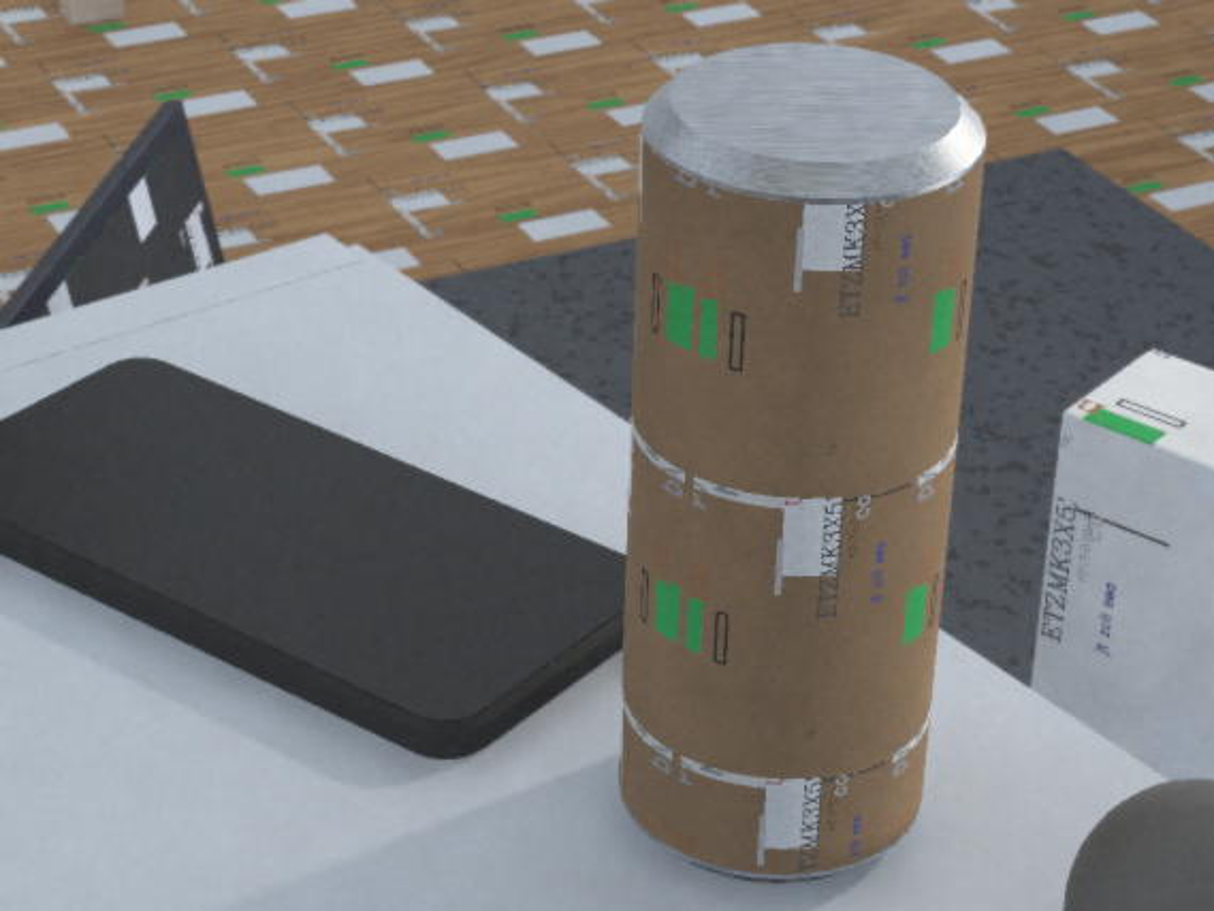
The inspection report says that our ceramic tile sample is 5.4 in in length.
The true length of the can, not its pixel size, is 5.5 in.
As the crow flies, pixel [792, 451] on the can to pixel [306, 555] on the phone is 5.8 in.
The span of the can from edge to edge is 2 in.
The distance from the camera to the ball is 18.3 in.
